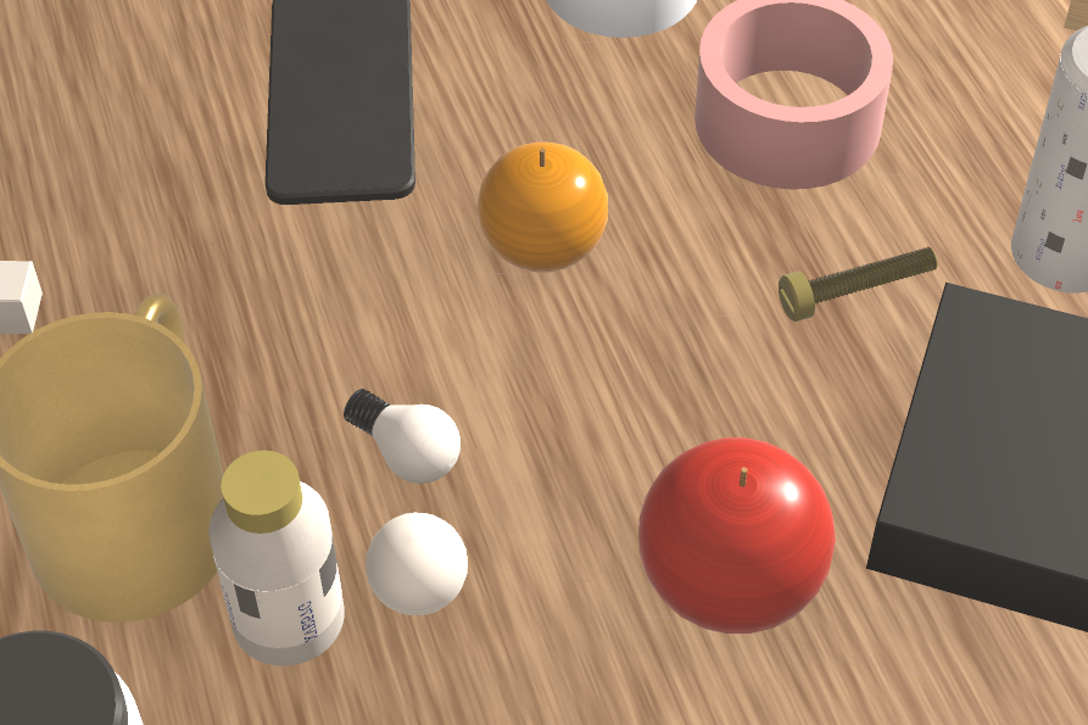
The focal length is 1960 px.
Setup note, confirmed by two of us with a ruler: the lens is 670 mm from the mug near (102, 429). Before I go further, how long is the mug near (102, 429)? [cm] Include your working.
Distance ≈ 67.0 cm (given)
Endpoints: (61, 319), (160, 614)
Size in pixels = sqrt((160 - 61)^2 + (614 - 319)^2) = 311 px
Physical size = distance * size in pixels / focal length = 67.0 * 311 / 1960 = 10.6 cm
